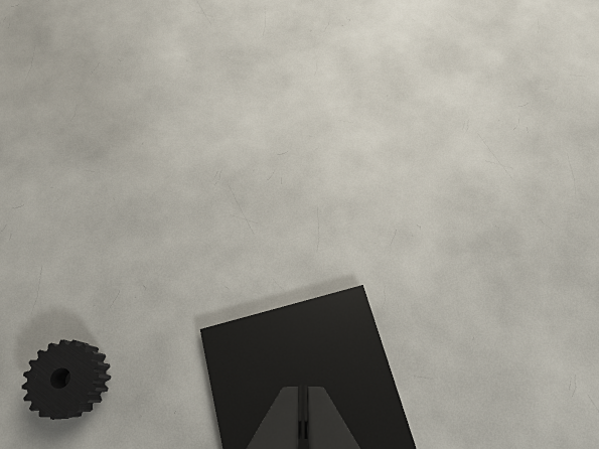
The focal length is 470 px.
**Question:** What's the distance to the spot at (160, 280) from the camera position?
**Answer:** 0.282 m

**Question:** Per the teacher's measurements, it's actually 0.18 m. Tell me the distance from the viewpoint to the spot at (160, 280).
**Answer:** 0.18 m

